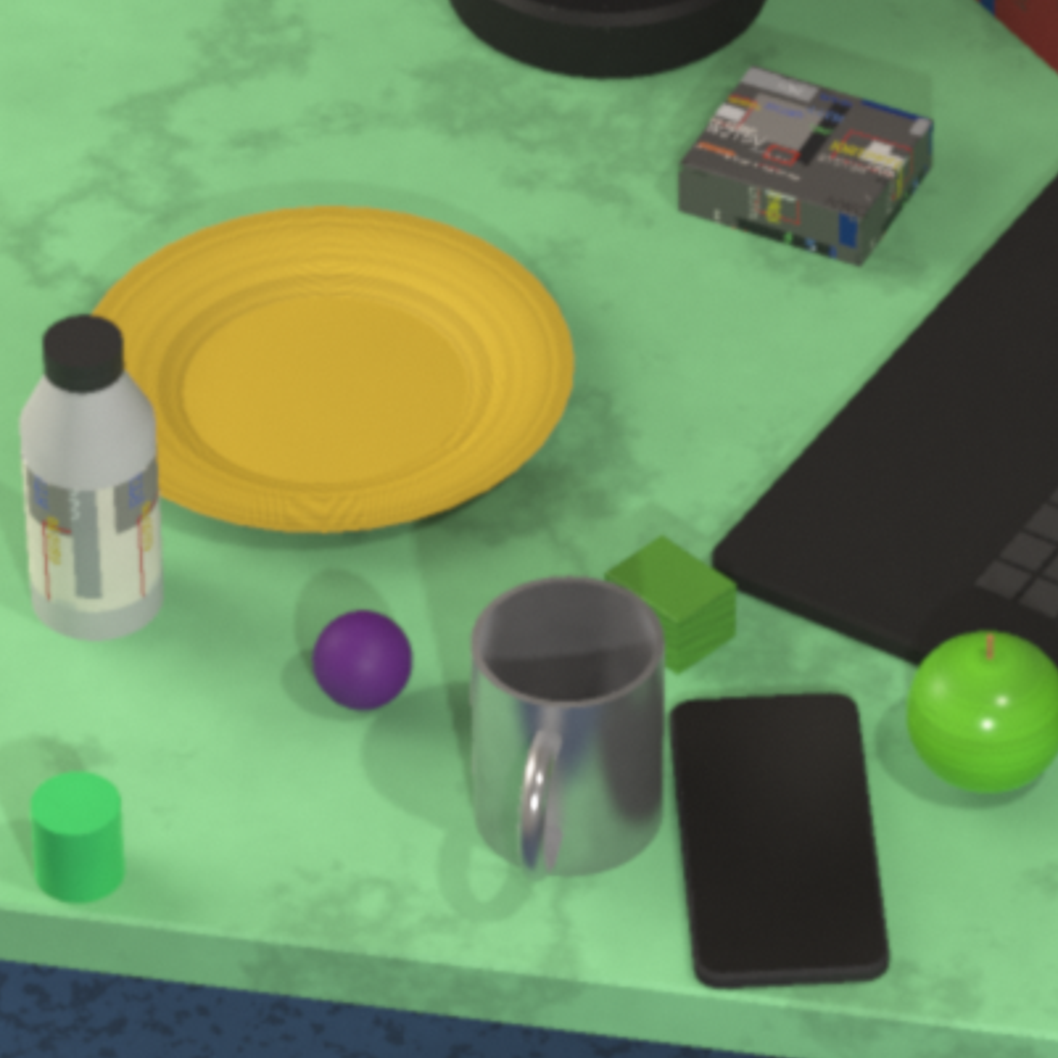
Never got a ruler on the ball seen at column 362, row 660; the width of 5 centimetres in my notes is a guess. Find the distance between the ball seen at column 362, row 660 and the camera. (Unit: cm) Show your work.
Actual size ≈ 3.6 cm
Edges: (327, 694), (396, 625)
Size in pixels = √((396 − 327)² + (694 − 625)²) = 98 px
Focal length ≈ 7760 px
Depth = focal length × actual size ÷ size in pixels = 7760 × 3.6 ÷ 98 = 285.1 cm
